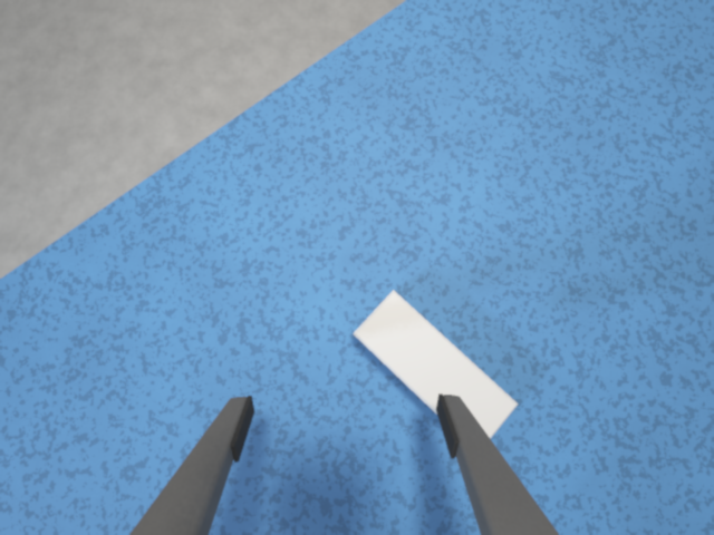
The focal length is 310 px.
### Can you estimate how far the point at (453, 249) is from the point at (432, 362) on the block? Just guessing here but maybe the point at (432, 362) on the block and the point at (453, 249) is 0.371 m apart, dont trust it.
0.067 m

